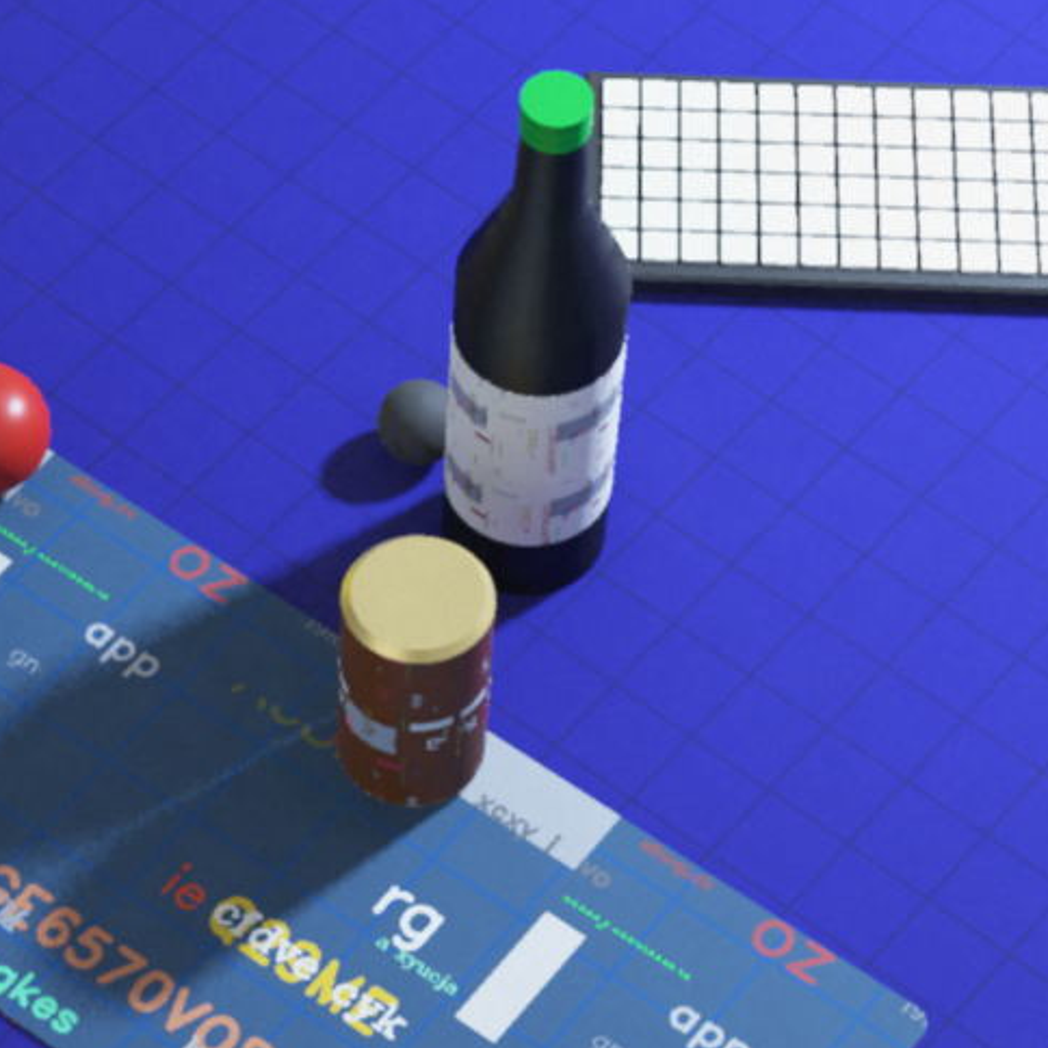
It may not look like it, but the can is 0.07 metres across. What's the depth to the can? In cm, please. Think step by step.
Actual span ~ 7.0 cm, as given
Endpoints: (341, 669), (490, 673)
Span in pixels = sqrt((490 - 341)**2 + (673 - 669)**2) = 149 px
Focal length ~ 4630 px
Distance = focal length * actual span / span in pixels = 4630 * 7.0 / 149 = 217.5 cm
